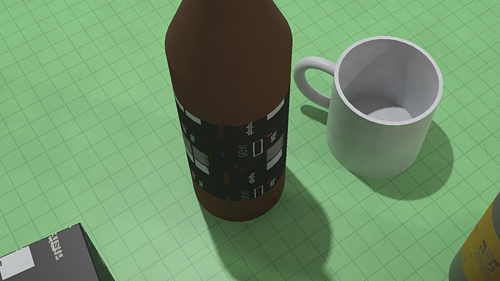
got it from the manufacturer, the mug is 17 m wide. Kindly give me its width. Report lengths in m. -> I think there's been a mix-up: it looks like 0.104 m, not 17 m.
